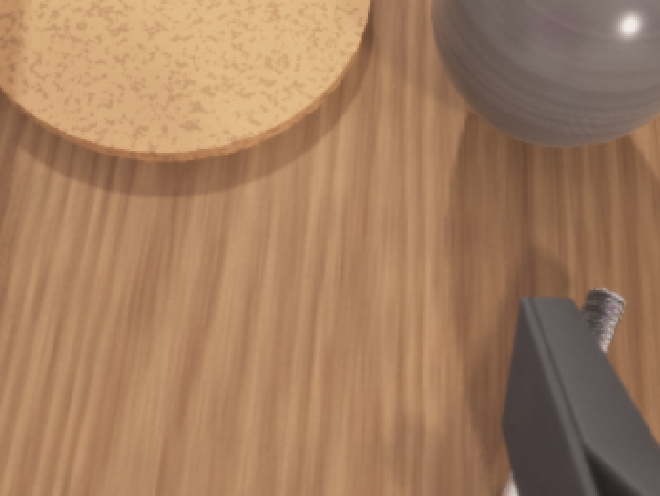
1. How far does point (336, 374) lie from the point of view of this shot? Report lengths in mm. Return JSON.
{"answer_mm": 156}
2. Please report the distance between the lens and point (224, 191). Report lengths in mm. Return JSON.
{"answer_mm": 170}
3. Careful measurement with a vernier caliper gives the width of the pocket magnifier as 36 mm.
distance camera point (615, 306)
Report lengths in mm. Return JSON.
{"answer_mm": 151}
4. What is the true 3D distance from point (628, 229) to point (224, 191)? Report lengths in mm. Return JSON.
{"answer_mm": 90}
